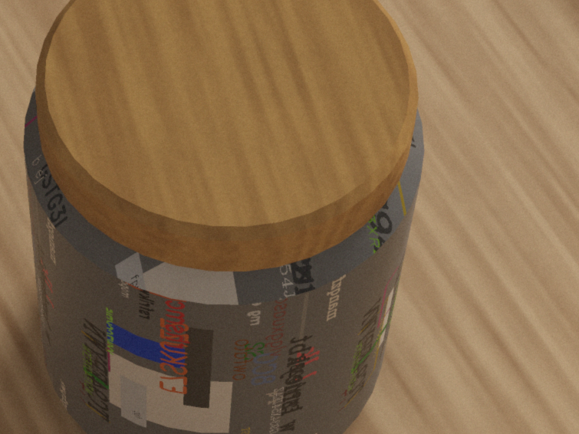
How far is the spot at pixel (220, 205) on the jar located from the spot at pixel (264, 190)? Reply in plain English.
About 0.9 centimetres.
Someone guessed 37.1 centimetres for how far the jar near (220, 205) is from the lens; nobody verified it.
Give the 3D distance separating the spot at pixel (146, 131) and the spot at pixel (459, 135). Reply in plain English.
About 15.7 centimetres.
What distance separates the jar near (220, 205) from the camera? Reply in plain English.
Around 36.1 centimetres.
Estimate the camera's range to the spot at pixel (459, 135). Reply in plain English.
Roughly 50.8 centimetres.
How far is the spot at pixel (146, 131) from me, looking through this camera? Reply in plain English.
It's roughly 37 centimetres from the lens.
